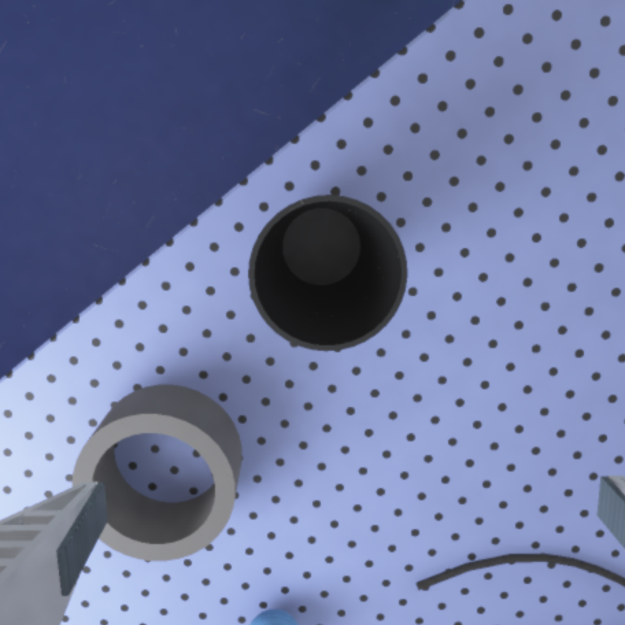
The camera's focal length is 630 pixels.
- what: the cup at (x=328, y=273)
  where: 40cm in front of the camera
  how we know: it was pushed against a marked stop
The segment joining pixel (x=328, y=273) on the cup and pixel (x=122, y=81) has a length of 72cm.
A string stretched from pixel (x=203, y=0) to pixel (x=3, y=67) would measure 33cm.
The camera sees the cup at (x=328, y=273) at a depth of 40cm.
